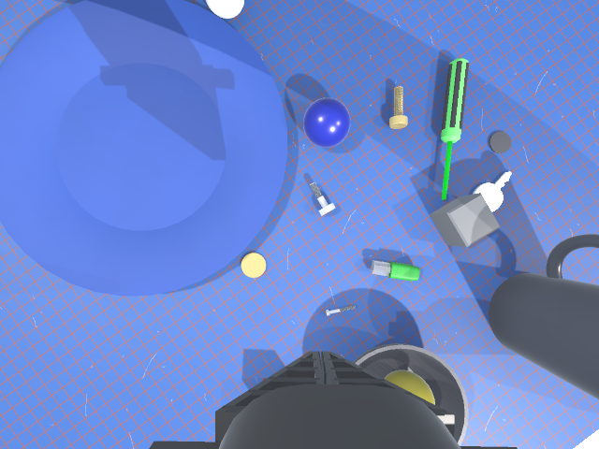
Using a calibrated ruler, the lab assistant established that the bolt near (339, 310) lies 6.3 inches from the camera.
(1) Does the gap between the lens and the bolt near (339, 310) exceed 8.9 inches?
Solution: No
